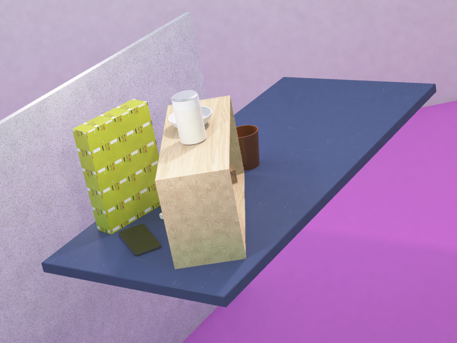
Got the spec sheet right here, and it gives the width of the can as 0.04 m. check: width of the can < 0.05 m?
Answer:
yes
